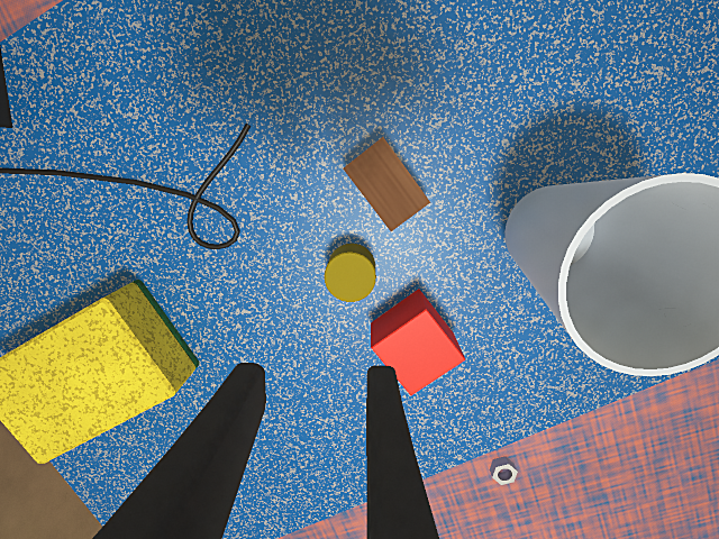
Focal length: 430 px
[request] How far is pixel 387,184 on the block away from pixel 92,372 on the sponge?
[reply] 208 mm.
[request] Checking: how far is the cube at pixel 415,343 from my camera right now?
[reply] 250 mm.
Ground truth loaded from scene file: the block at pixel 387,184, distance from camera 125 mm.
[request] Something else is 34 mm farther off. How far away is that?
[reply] 159 mm.
